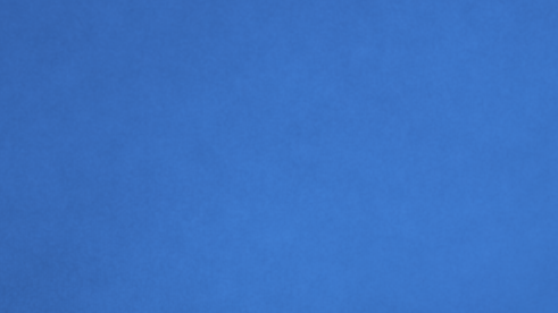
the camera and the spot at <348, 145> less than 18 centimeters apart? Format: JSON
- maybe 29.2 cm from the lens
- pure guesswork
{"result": true}
